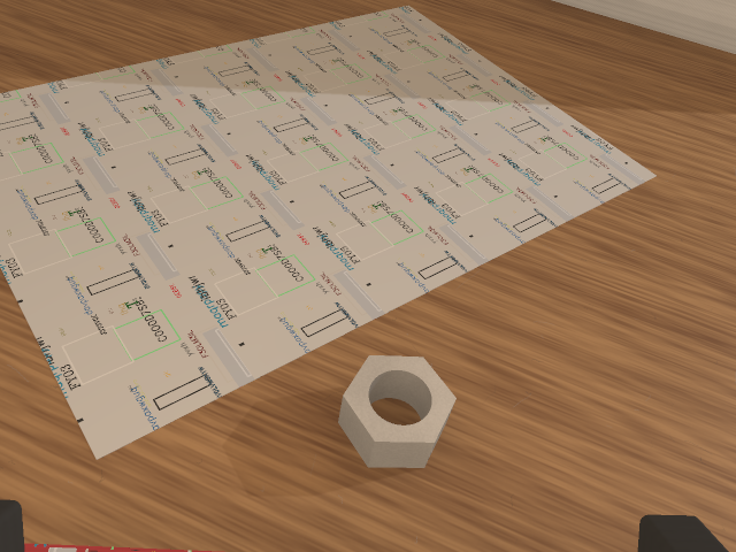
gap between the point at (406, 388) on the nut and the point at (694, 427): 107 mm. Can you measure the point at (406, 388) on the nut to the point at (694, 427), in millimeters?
107 mm.

